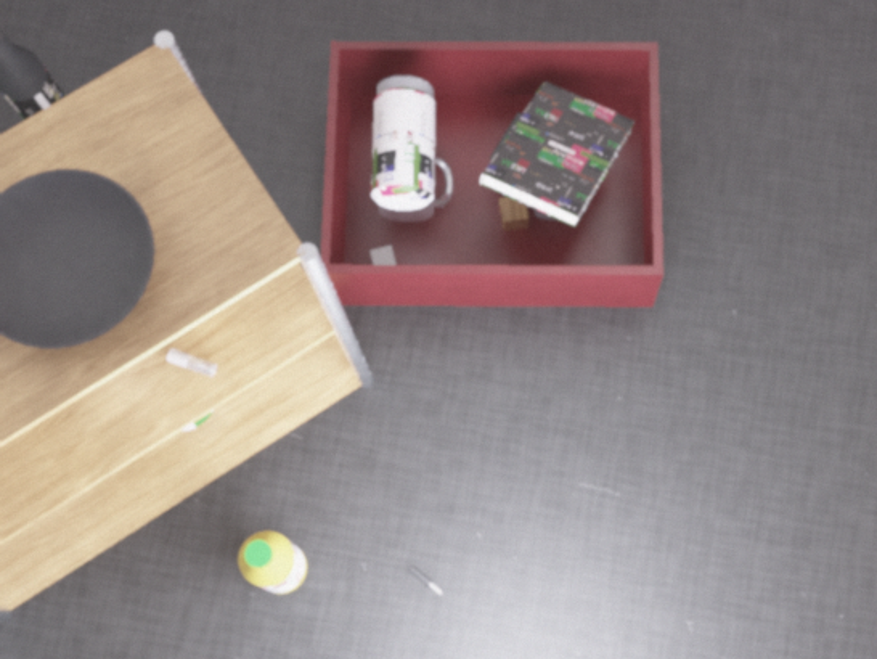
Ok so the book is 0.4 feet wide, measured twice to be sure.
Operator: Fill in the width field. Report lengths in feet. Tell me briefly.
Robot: The true width of the book is 0.4 feet.
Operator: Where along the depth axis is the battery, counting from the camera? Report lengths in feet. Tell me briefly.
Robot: The z-distance from the camera to the battery is 4.3 feet.
